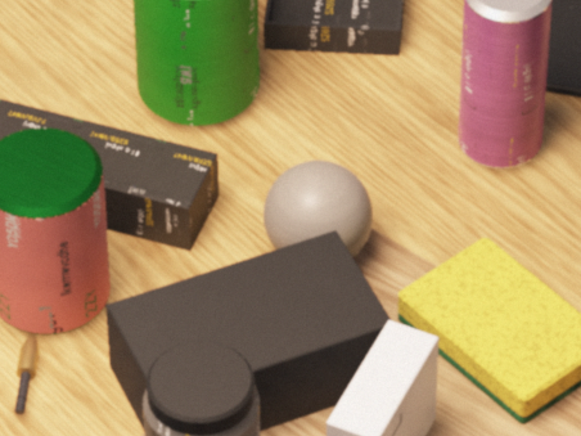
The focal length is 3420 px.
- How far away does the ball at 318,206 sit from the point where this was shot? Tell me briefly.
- 2.05 meters from the camera.
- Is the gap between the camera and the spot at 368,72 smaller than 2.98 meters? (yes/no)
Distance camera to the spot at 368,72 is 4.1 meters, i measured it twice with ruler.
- No.
